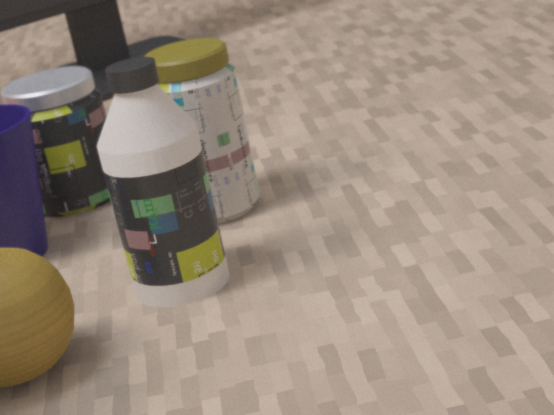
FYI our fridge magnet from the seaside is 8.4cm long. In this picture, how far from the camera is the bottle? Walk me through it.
True size ≈ 15.4 cm
Edges: (127, 59), (188, 303)
Size in pixels = sqrt((188 - 127)^2 + (303 - 59)^2) = 252 px
Focal length ≈ 1080 px
Distance = focal length * true size / size in pixels = 1080 * 15.4 / 252 = 66.0 cm
